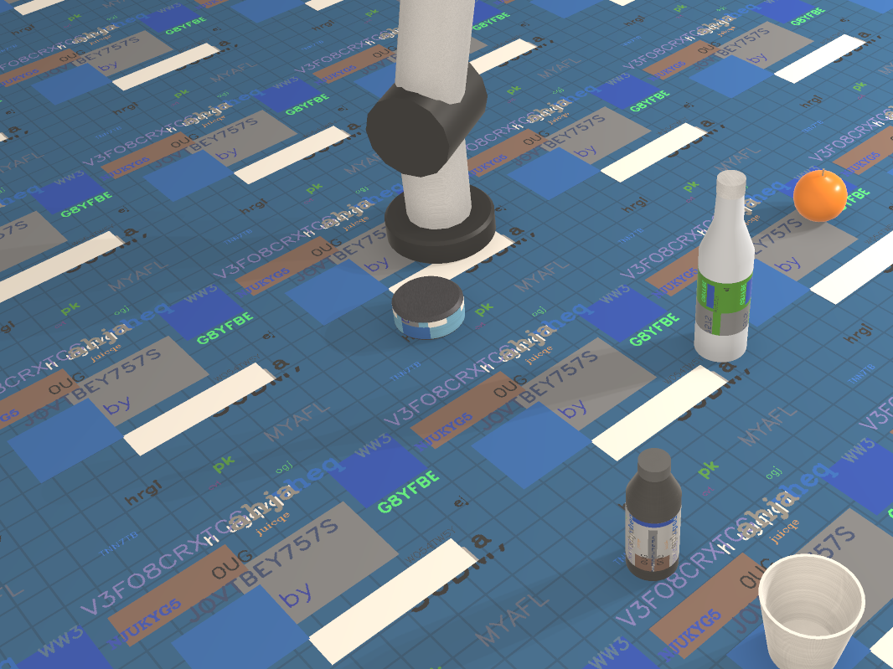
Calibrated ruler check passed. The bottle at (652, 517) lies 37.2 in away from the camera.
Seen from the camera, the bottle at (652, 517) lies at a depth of 37.2 in.
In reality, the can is 2.7 in wide.
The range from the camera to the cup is 37.5 in.
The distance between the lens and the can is 47.9 in.
